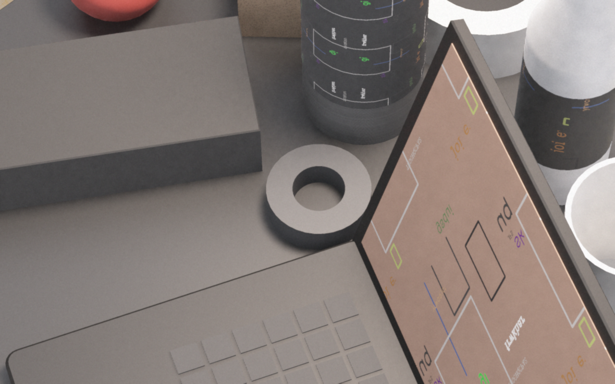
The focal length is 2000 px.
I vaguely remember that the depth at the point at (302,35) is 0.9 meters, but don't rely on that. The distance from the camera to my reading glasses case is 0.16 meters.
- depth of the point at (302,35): 1.2 meters
